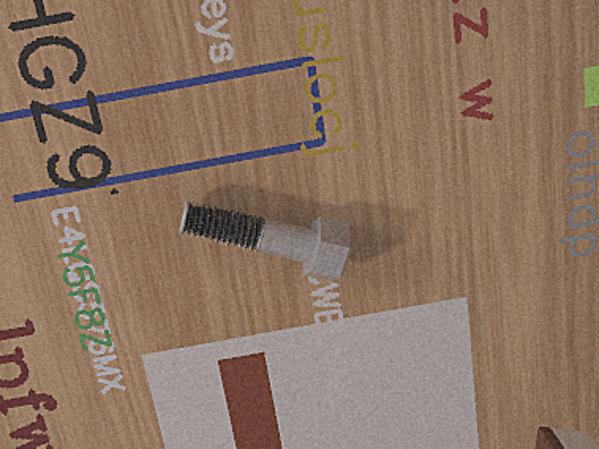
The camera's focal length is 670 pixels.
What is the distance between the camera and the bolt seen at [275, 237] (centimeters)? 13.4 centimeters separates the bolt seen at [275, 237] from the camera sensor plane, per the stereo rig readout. 13.4 cm
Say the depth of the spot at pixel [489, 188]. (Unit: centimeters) about 14.6 cm
